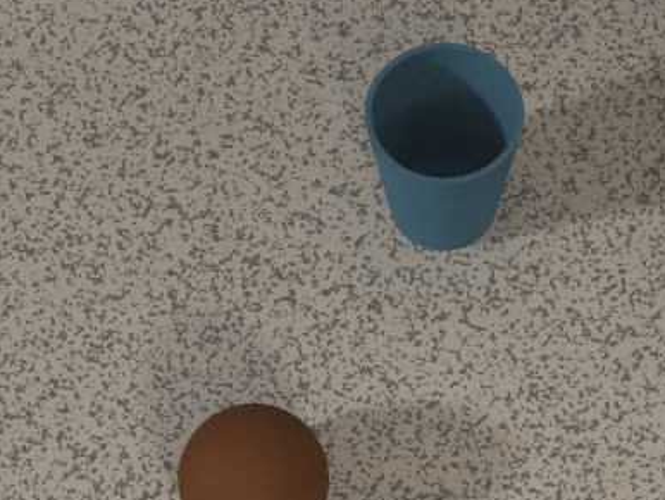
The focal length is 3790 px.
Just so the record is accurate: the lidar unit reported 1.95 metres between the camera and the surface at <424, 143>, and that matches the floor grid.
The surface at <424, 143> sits 1.95 metres from the camera.
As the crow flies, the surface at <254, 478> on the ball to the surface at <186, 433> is 0.1 metres.
